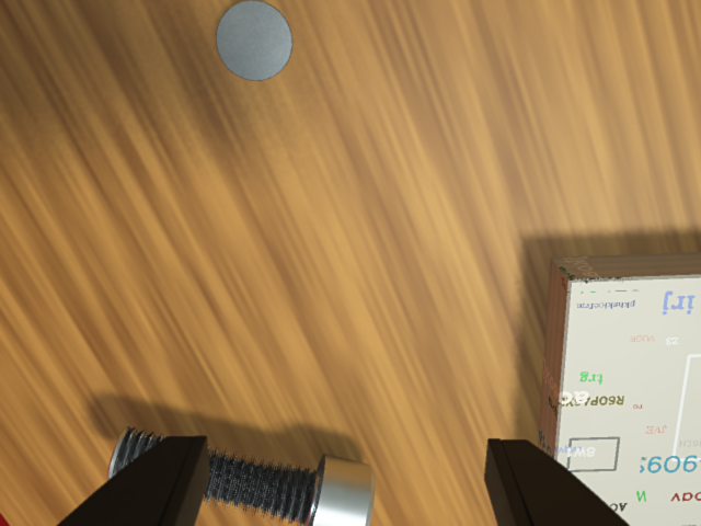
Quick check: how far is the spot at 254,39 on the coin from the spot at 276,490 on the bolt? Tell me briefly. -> Straight line: 5.6 in.
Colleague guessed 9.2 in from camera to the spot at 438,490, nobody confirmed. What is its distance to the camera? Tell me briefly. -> 9.4 in, roughly.
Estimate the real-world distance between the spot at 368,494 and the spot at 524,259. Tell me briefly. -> Just about 3.6 in.
